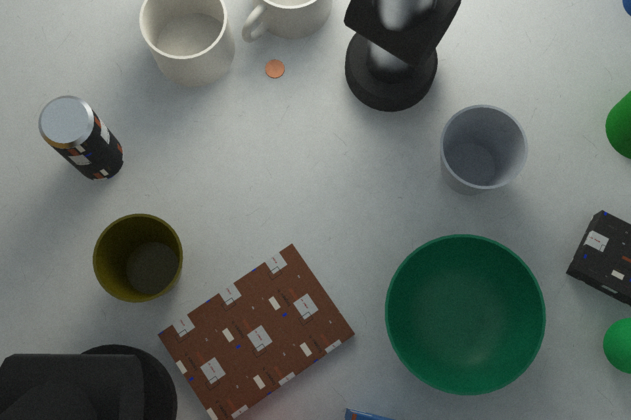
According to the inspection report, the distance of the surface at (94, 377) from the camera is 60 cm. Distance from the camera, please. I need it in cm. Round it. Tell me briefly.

The camera depth at the surface at (94, 377) is 60 cm.

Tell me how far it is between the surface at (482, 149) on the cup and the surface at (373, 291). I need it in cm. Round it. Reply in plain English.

Straight-line distance, the surface at (482, 149) on the cup to the surface at (373, 291): 18 cm.

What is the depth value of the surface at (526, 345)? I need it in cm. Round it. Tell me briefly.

The surface at (526, 345) is at a depth of 75 cm.

